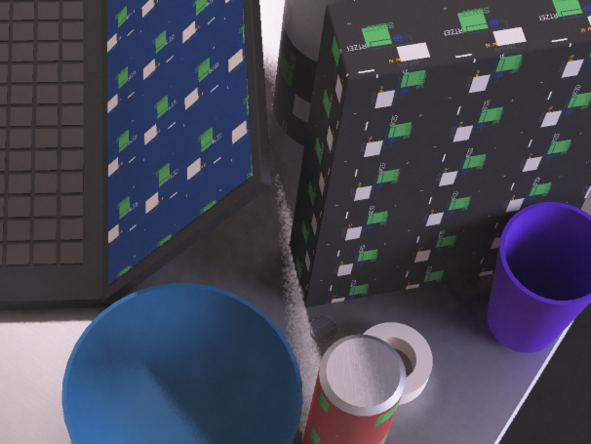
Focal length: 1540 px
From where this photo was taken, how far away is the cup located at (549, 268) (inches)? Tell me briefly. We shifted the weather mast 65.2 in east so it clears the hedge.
The z-distance from the camera to the cup located at (549, 268) is 42.9 in.

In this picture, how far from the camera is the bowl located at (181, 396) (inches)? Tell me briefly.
The distance from the camera to the bowl located at (181, 396) is 41.7 in.

